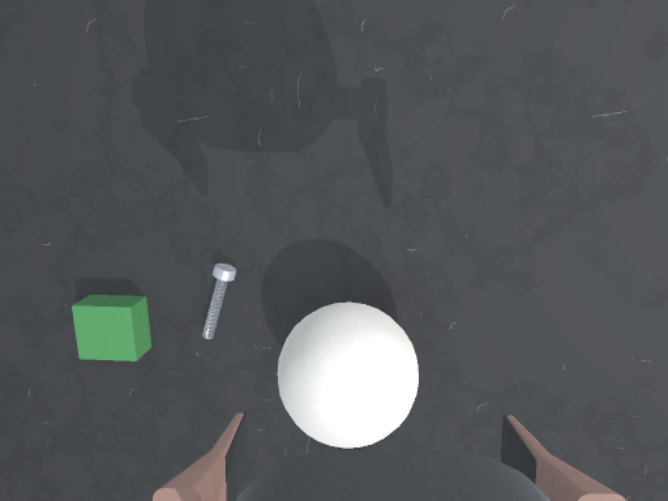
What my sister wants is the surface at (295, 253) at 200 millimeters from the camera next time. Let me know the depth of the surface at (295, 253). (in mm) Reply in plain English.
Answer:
Around 264 millimeters.
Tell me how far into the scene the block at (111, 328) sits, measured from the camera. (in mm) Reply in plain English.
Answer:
It's about 265 millimeters away.
